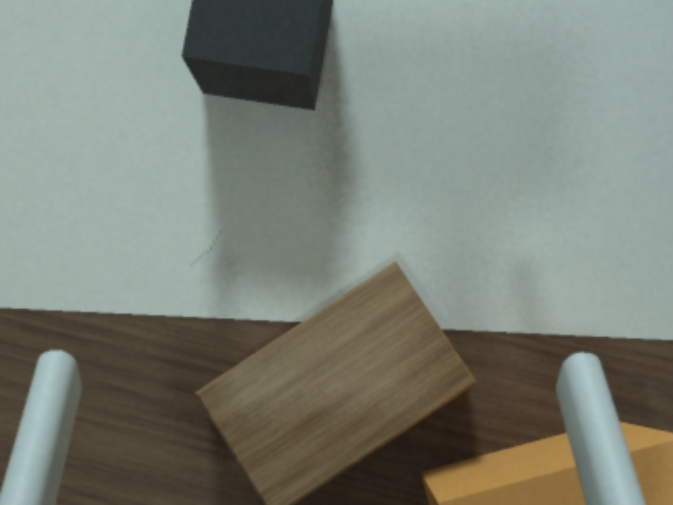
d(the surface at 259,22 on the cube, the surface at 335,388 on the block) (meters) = 0.084
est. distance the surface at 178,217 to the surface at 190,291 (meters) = 0.019
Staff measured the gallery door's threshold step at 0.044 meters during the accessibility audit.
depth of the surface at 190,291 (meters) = 0.232
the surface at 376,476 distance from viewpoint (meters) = 0.226
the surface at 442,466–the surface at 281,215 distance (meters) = 0.073
